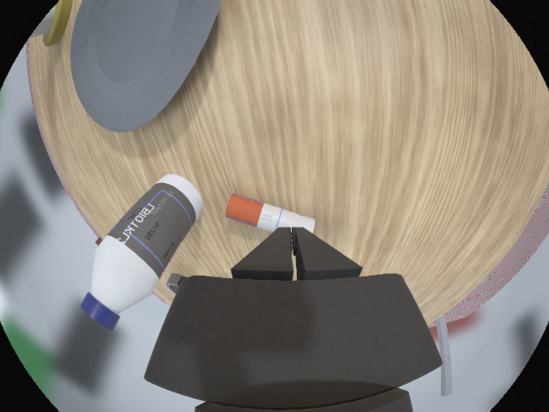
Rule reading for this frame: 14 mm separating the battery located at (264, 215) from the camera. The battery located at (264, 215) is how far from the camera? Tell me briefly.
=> I think there's been a mix-up: it looks like 14 cm, not 14 mm.
